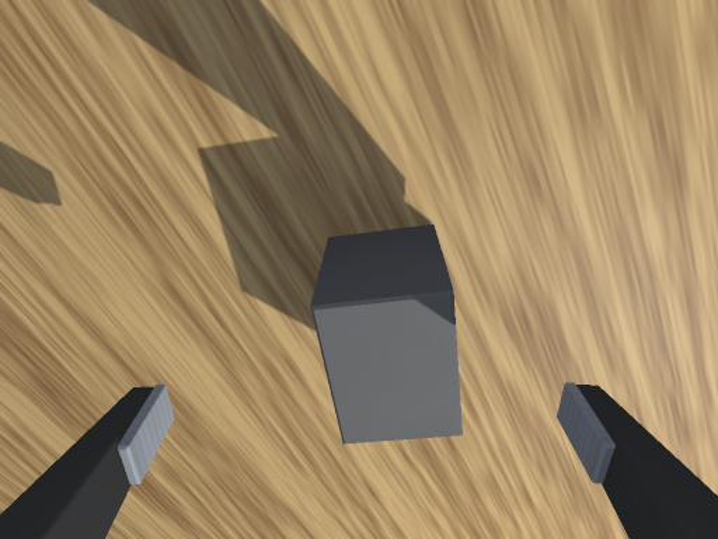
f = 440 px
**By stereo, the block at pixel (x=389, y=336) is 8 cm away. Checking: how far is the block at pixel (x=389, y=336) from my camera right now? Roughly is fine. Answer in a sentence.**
Measured from the camera, the block at pixel (x=389, y=336) is 8 cm away.

